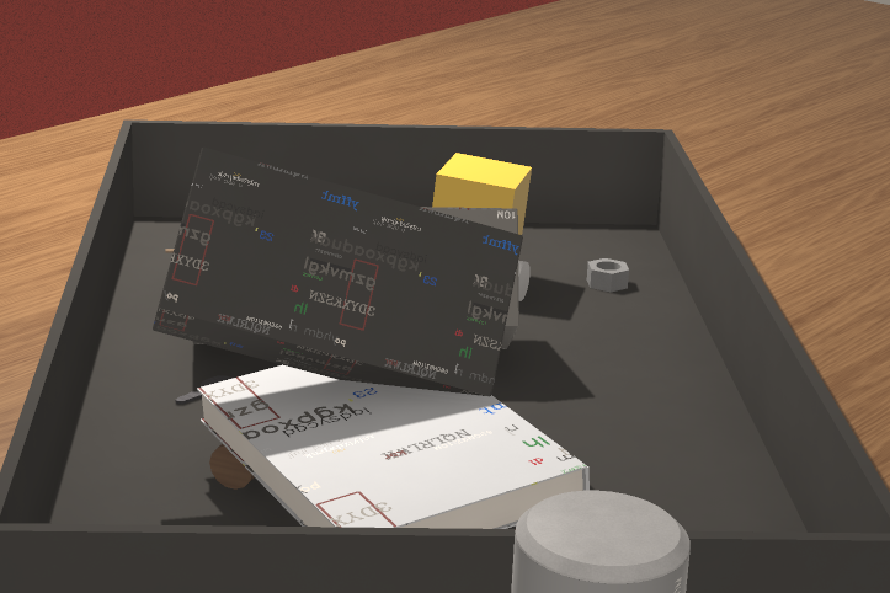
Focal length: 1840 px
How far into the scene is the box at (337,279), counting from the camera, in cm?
94.9 cm
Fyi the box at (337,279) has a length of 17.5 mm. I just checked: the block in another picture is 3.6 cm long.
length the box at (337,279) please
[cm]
Roughly 17.5 cm. The 17.5 mm figure must have the wrong number or unit.
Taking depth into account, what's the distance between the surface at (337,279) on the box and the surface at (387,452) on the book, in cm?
10.2 cm
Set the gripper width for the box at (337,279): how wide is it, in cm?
9.8 cm
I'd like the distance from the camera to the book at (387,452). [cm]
89.7 cm
